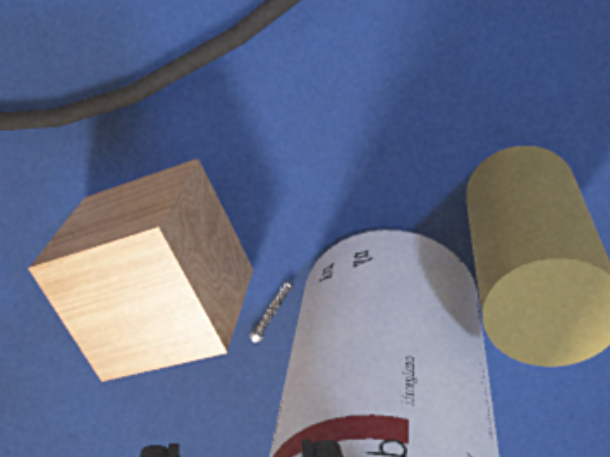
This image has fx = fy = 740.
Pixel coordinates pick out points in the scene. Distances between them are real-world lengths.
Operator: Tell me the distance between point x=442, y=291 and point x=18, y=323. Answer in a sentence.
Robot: The Euclidean distance from point x=442, y=291 to point x=18, y=323 measures 158 mm.
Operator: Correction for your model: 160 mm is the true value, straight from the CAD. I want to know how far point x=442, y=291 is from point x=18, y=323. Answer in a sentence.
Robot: Point x=442, y=291 and point x=18, y=323 are 160 mm apart.
